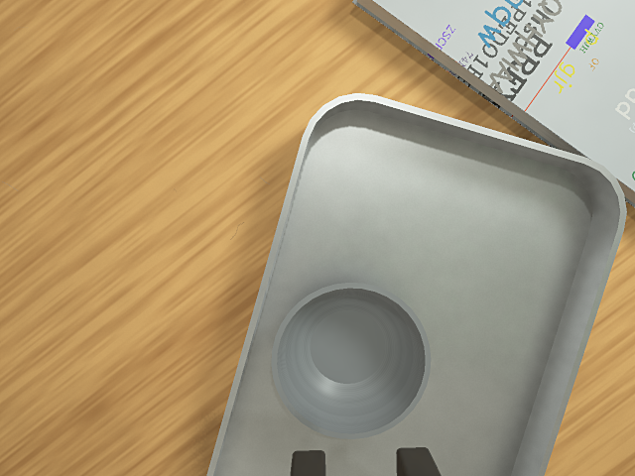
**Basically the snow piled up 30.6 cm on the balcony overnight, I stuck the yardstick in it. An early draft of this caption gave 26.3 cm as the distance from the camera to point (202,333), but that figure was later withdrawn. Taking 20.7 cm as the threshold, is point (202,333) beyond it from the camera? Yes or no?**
Yes.

